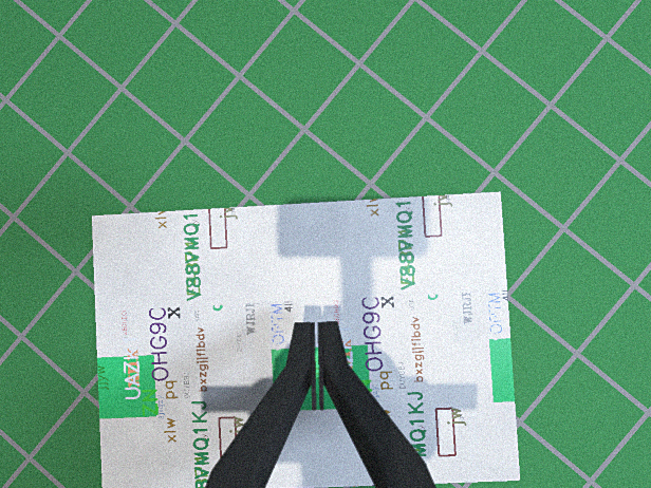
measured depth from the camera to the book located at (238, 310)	6 inches.
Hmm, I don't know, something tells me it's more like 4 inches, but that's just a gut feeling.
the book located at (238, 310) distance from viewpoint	6 inches.
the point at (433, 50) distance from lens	7 inches.
